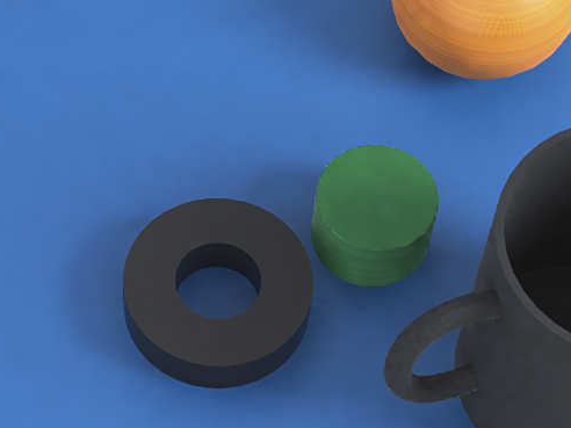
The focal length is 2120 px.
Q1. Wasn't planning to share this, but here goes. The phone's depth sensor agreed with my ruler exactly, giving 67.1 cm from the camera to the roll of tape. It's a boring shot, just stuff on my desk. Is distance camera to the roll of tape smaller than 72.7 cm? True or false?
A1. True

